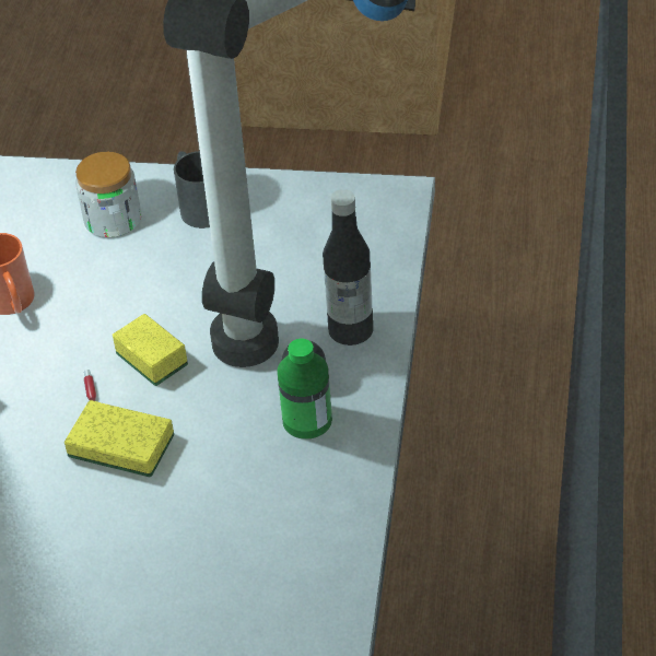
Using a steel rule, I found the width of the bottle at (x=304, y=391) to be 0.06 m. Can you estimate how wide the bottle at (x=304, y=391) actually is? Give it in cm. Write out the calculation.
Real size = 6.0 cm (given)
No estimate is needed, so the answer is 6.0 cm.
